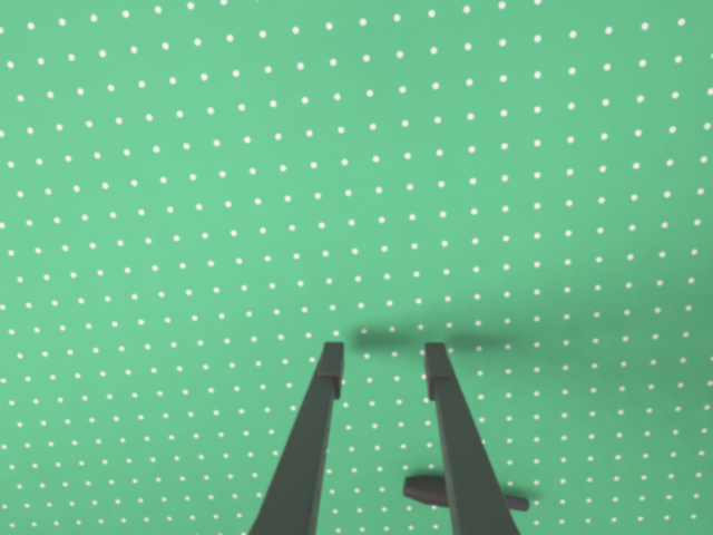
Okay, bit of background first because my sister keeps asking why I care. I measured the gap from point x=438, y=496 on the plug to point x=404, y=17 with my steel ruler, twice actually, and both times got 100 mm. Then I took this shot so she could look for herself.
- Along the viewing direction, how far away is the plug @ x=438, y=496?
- ~126 mm
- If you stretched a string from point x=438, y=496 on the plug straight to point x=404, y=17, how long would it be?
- 100 mm
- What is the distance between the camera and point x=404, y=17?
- ~98 mm
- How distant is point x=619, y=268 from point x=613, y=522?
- ~65 mm
